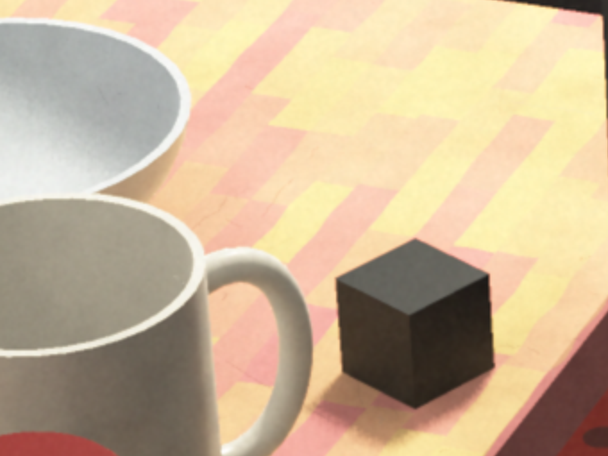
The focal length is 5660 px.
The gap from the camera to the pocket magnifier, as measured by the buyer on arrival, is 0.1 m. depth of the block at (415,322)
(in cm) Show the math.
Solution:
Real span ≈ 4.5 cm
Endpoints: (338, 329), (490, 318)
Apparent span = √((490 - 338)² + (329 - 318)²) = 152 px
Distance = focal length · real span / apparent span = 5660 · 4.5 / 152 = 167.6 cm
